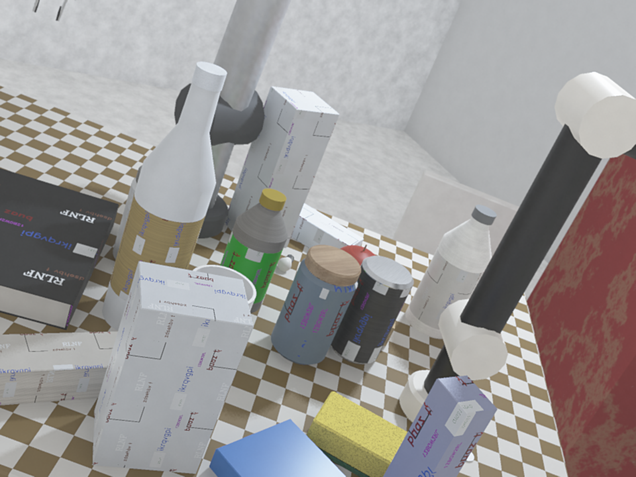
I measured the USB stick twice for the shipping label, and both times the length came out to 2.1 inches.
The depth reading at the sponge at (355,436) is 30.3 inches.
